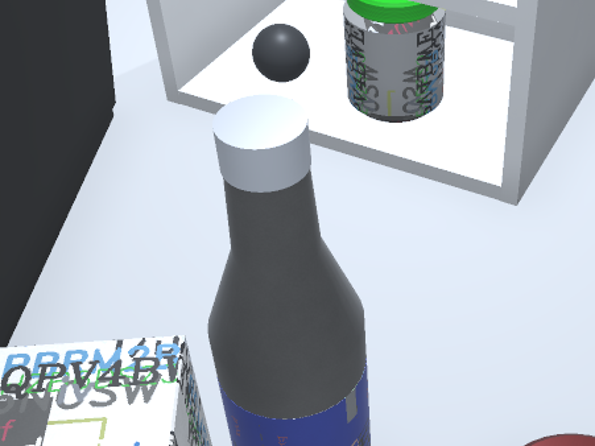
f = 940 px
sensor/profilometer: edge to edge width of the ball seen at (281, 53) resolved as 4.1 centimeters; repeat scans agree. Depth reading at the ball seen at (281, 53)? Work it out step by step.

Actual size = 4.1 cm (your figure)
Endpoints: (252, 52), (309, 52)
Size in pixels = 309 − 252 = 57 px
Depth = focal length × actual size / size in pixels = 940 × 4.1 / 57 = 67.6 cm
